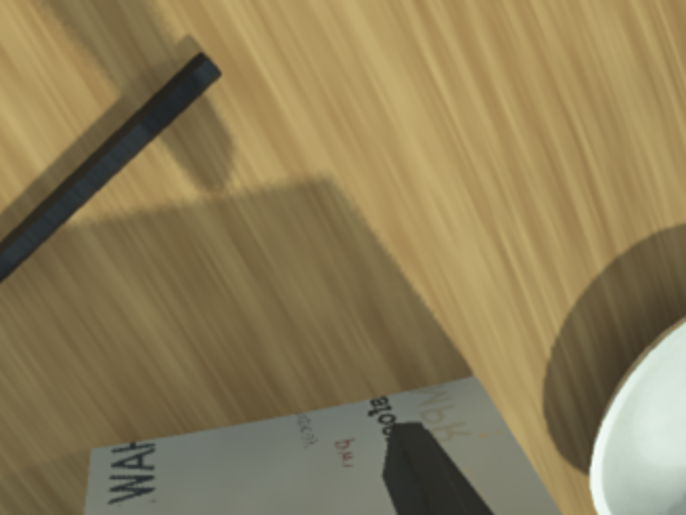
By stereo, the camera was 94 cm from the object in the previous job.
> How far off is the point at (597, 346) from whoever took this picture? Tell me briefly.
The depth at the point at (597, 346) is 23.8 cm.
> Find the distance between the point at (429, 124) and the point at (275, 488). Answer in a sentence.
The vector from the point at (429, 124) to the point at (275, 488) has a length of 8.9 cm.
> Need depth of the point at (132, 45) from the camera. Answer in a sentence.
The range from the camera to the point at (132, 45) is 18.4 cm.
